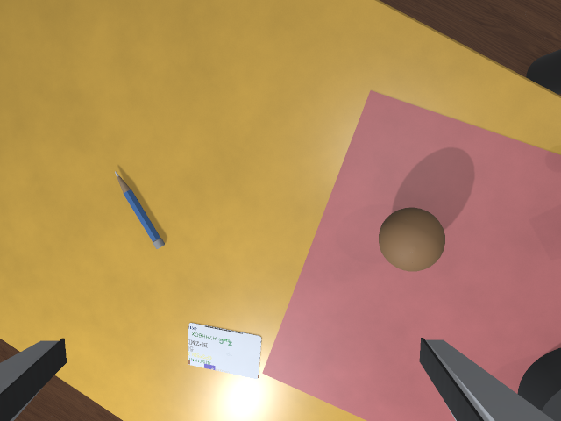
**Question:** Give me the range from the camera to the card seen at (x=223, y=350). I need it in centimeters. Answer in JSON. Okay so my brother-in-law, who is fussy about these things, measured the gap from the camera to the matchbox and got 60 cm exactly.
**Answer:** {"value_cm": 46.4}

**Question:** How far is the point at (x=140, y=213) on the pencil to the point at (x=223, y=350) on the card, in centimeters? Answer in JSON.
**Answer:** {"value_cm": 17.9}

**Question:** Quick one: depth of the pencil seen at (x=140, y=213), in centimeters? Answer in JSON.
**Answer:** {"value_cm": 44.2}

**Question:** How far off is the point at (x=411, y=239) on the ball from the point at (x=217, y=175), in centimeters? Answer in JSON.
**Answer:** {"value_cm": 20.2}

